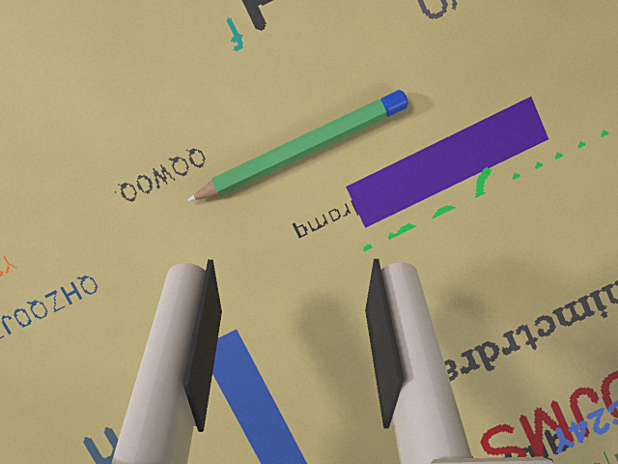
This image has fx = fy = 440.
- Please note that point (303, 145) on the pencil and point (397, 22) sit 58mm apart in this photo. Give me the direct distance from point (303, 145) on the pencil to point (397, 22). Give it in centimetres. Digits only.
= 5.8
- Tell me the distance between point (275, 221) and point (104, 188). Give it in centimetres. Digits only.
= 6.7
